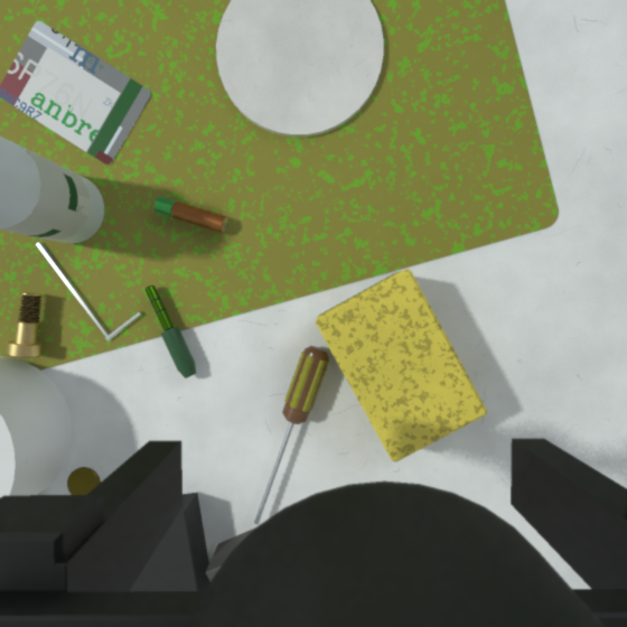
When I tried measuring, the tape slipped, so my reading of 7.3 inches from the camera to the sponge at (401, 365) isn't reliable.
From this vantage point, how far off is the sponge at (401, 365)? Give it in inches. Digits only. 8.5
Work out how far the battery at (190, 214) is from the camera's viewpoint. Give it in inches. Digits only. 9.5
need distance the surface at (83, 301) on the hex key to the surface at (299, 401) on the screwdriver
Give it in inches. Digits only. 6
